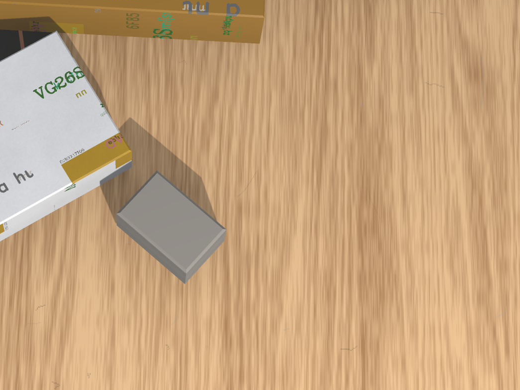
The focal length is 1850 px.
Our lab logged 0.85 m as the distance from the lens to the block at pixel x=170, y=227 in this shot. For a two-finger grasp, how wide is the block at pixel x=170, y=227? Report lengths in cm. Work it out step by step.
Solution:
Distance = 85.0 cm (given)
Edges: (134, 195), (207, 258)
Apparent size = √((207 − 134)² + (258 − 195)²) = 96 px
Physical size = distance × apparent size / focal length = 85.0 × 96 / 1850 = 4.4 cm
